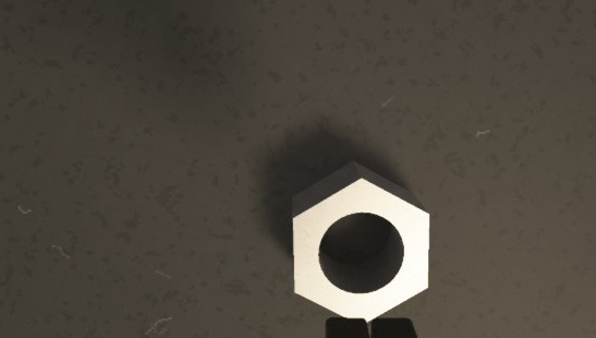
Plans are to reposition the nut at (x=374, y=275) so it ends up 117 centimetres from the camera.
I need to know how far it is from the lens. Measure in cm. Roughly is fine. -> 17 centimetres.
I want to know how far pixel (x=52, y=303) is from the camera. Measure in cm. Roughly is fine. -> 19 centimetres.
